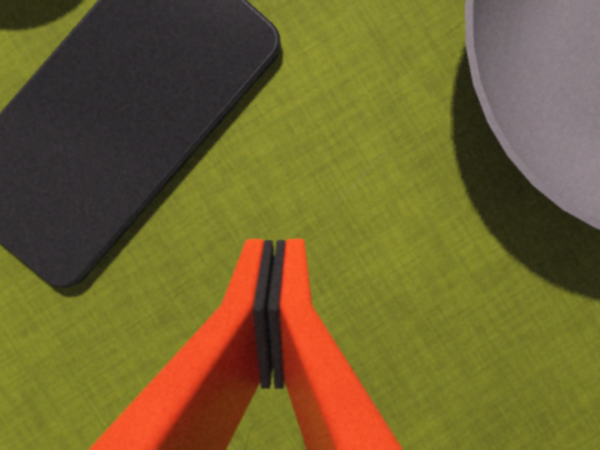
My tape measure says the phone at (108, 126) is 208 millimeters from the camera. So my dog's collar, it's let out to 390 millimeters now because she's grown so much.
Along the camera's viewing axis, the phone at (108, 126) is 208 millimeters out.
